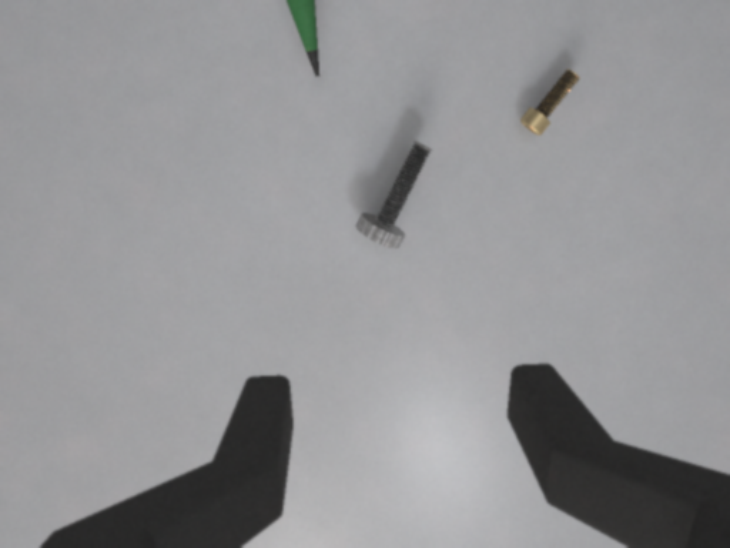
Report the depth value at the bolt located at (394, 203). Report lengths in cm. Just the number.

25.2

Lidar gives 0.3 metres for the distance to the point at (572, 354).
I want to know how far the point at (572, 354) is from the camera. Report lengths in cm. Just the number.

30

